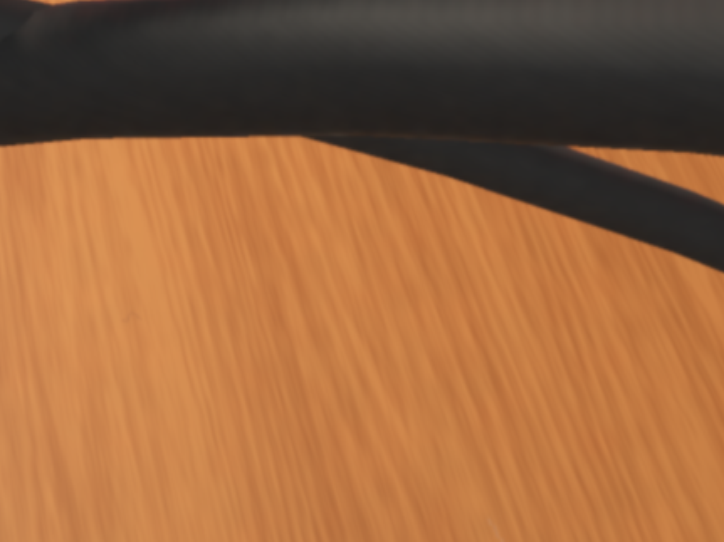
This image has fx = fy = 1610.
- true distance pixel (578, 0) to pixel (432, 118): 1.3cm.
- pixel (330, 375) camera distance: 38.2cm.
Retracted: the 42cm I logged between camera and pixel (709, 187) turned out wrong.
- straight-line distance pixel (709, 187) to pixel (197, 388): 14.7cm.
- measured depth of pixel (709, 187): 42.5cm.
